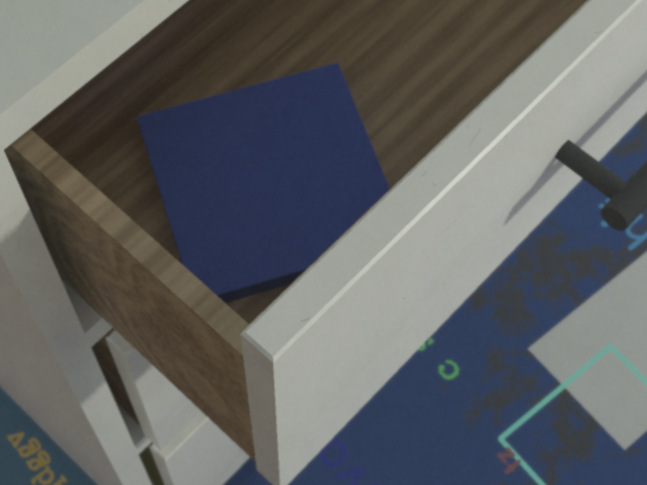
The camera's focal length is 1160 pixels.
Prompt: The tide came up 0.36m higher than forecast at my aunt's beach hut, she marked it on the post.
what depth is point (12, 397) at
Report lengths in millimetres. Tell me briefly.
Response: The depth of point (12, 397) is 759 millimeters.

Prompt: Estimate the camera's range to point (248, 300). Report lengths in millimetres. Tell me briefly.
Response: The camera sees point (248, 300) at a depth of 453 millimeters.

